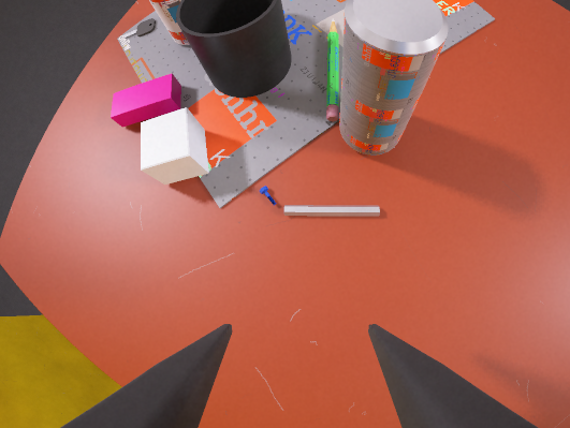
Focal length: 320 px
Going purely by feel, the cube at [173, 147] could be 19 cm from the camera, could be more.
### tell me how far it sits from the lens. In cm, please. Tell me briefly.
Approximately 22.7 cm.

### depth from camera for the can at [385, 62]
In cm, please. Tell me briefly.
Depth: 13.3 cm.

